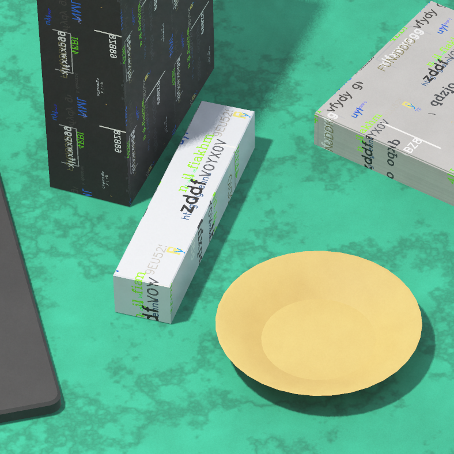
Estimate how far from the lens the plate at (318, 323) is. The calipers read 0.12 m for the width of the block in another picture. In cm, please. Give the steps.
True size: about 14.1 cm
Edges: (215, 323), (421, 323)
Size in pixels = 421 - 215 = 206 px
Focal length: about 2870 px
Distance from the camera = focal length * true size / size in pixels = 2870 * 14.1 / 206 = 196.4 cm
